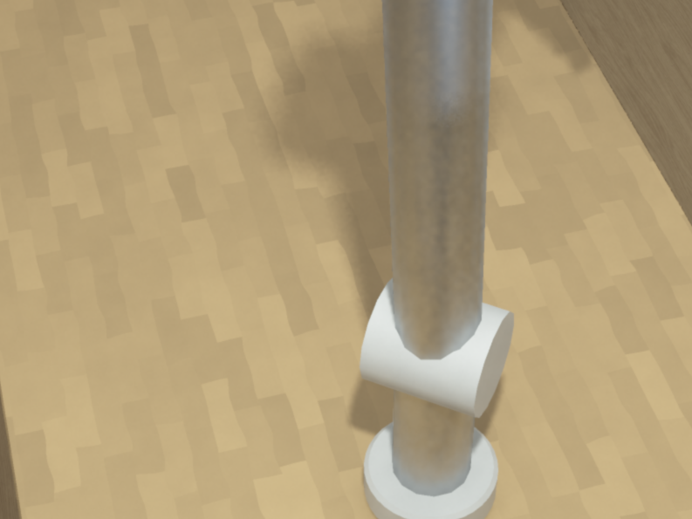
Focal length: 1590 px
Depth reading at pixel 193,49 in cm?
180

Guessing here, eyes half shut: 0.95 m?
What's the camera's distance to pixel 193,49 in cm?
180

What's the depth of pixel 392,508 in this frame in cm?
134

